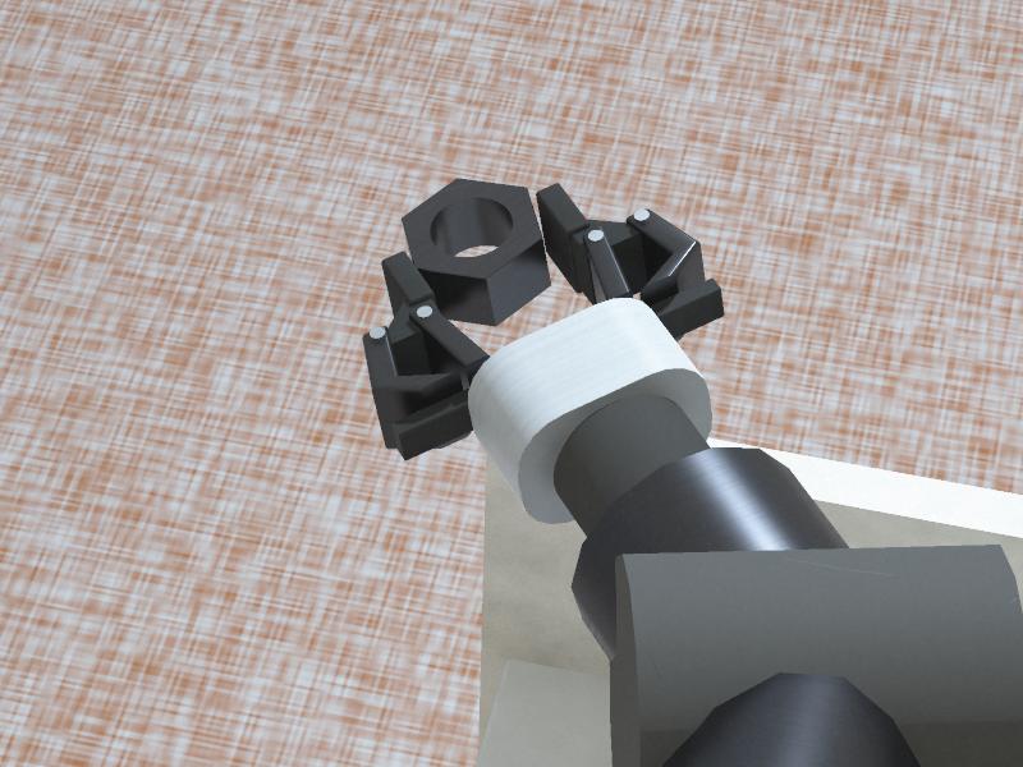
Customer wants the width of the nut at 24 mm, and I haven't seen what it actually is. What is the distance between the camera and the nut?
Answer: Approx. 1036 mm.
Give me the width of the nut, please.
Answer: Approx. 37 mm.
